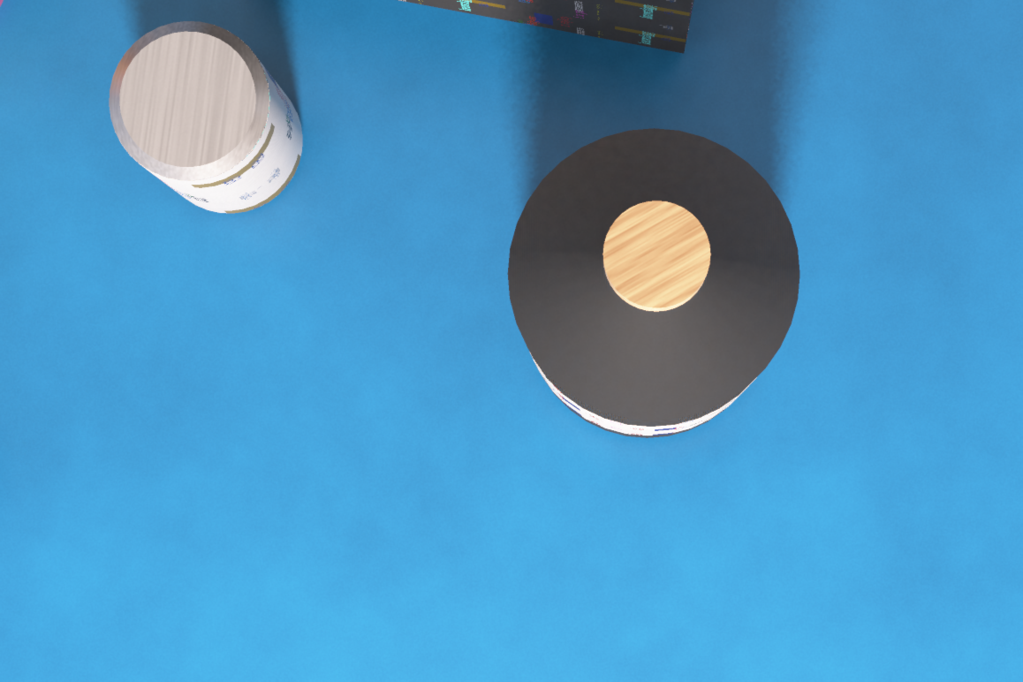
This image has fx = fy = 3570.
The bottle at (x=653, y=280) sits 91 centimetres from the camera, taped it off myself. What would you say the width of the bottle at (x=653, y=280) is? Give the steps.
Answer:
Distance from the camera = 91.0 cm (your figure)
Edges: (546, 381), (757, 171)
Apparent span = sqrt((757 - 546)**2 + (381 - 171)**2) = 298 px
True span = distance from the camera * apparent span / focal length = 91.0 * 298 / 3570 = 7.6 cm
